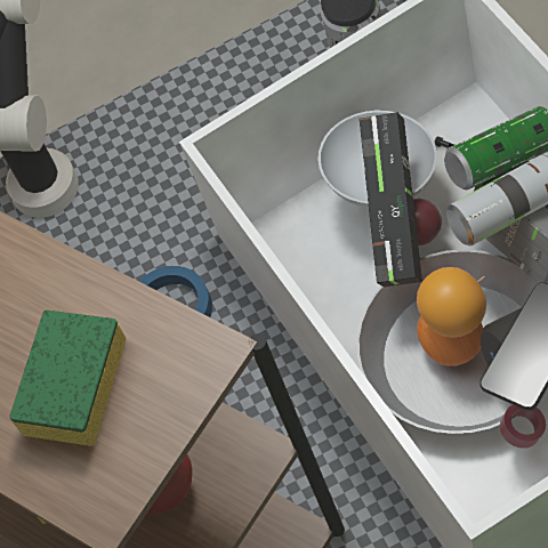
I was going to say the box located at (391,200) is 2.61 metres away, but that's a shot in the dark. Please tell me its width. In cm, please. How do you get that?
Depth ≈ 203.6 cm
Endpoints: (367, 202), (413, 197)
Apparent size = √((413 - 367)² + (202 - 197)²) = 46 px
Focal length ≈ 1760 px
Real size = depth · apparent size / focal length = 203.6 · 46 / 1760 = 5.3 cm
